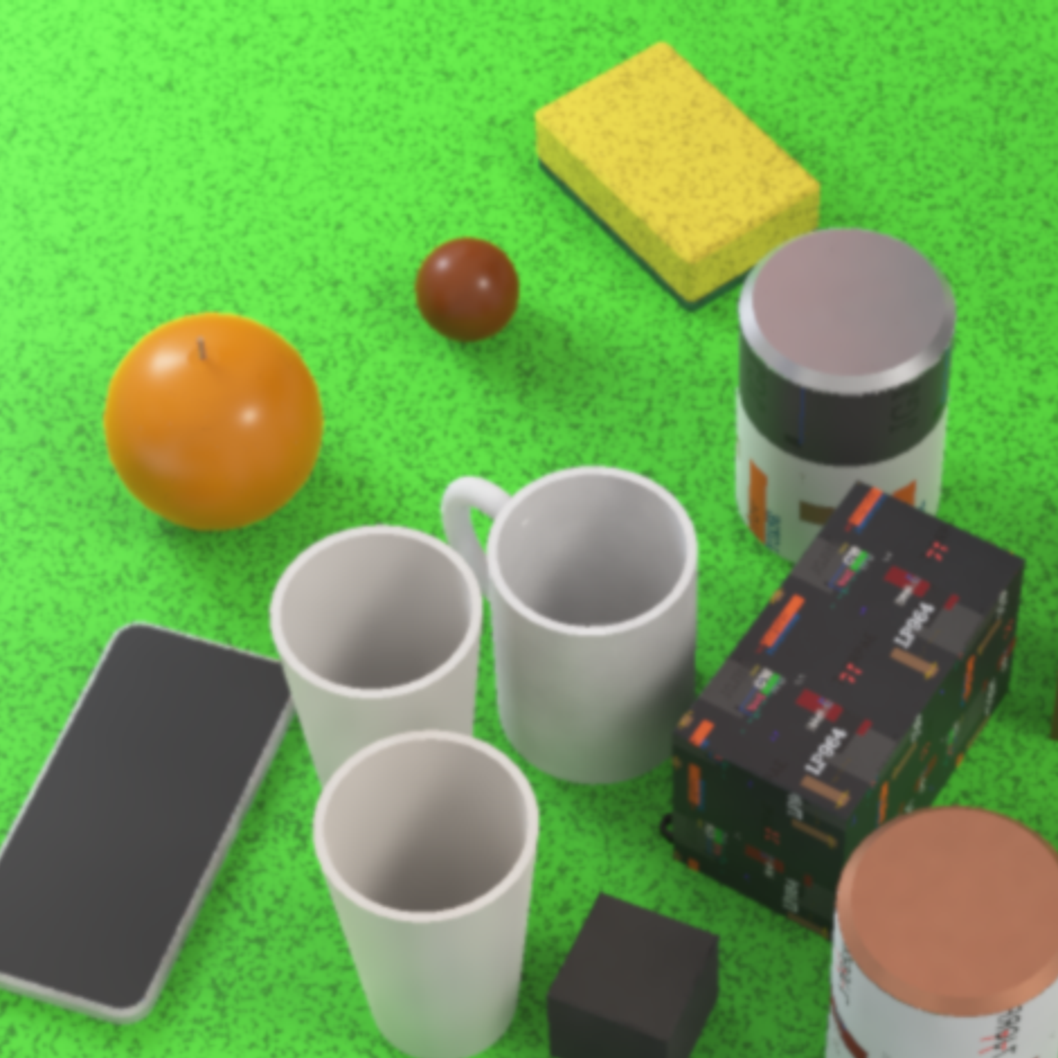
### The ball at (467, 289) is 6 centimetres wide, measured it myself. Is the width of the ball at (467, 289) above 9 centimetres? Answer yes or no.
no

